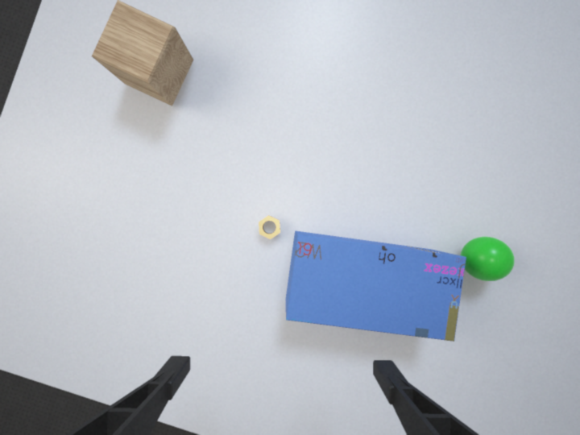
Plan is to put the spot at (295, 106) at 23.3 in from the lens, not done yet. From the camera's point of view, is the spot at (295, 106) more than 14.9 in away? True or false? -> false
